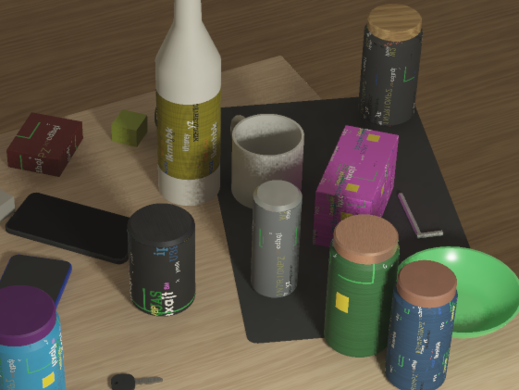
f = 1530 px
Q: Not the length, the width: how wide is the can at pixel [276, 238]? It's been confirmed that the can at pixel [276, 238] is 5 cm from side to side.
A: 5 cm
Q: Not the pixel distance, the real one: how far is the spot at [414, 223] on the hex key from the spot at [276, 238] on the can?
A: 22 cm
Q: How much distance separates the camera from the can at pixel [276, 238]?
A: 162 cm
